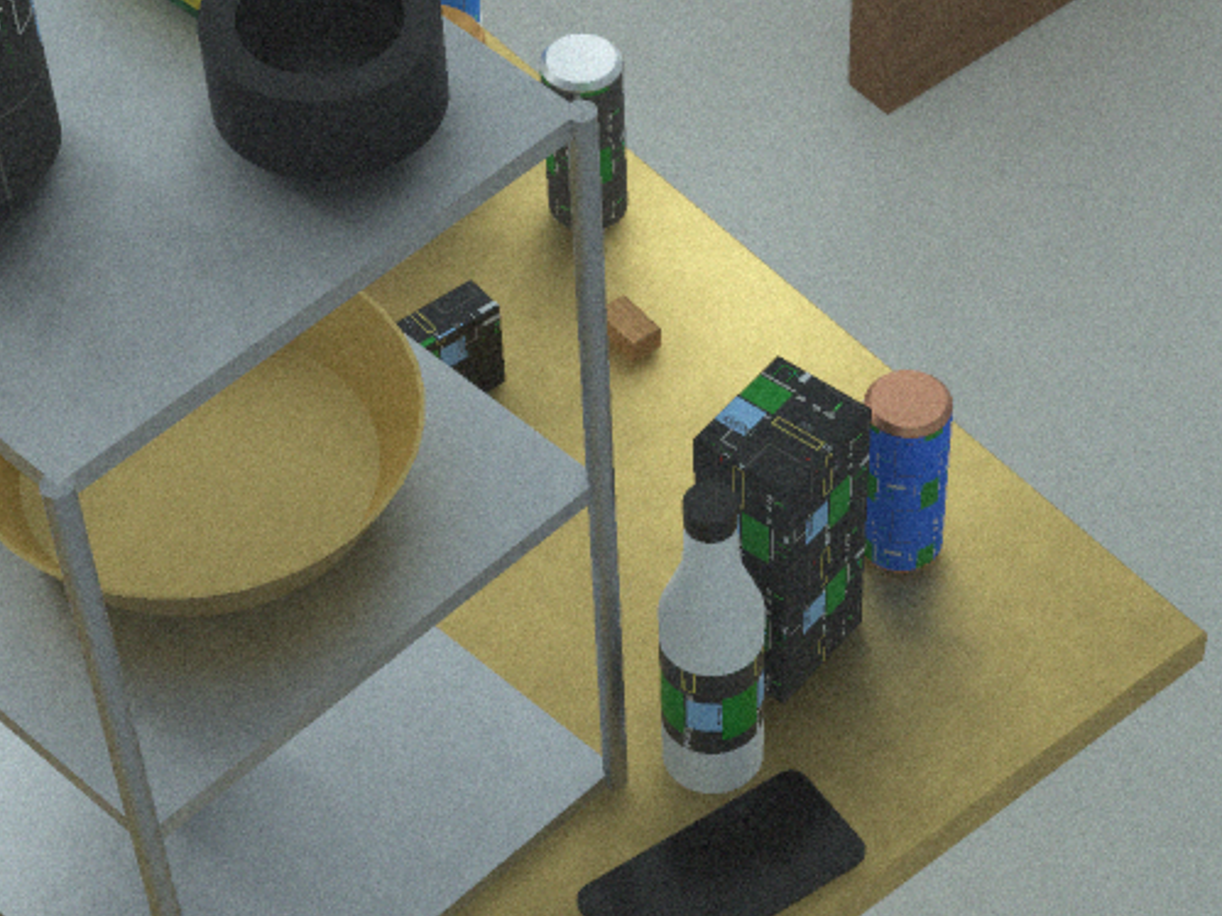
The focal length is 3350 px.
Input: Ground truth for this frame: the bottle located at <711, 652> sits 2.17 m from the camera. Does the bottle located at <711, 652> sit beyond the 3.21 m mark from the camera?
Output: no
